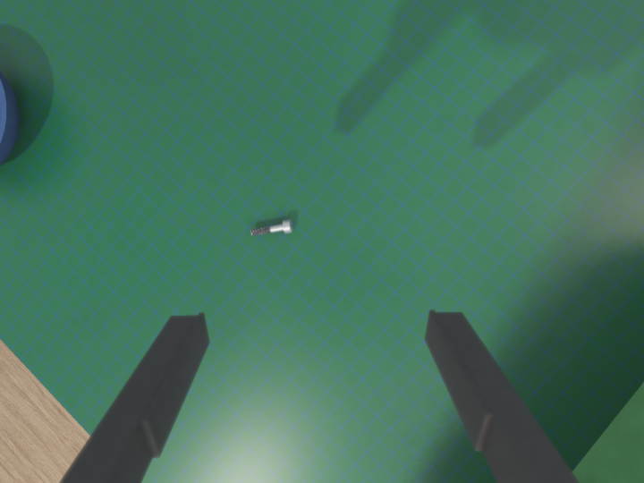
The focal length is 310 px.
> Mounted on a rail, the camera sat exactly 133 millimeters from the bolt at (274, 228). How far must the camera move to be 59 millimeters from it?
74 millimeters.
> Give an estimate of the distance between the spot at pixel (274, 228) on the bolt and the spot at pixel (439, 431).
109 millimeters.
